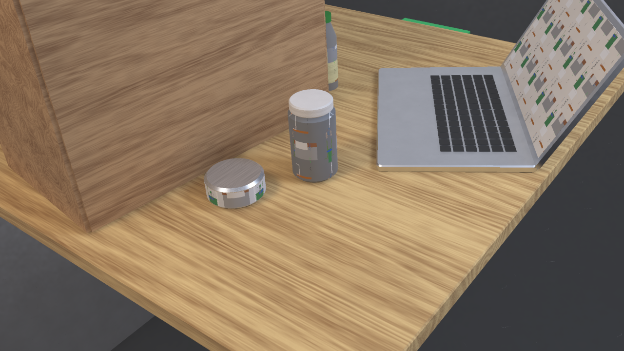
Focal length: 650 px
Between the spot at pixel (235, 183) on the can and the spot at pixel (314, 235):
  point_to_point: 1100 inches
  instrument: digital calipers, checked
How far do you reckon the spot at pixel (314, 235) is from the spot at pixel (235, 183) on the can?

About 5.4 inches, going by the photo. Is 1100 inches a typo?

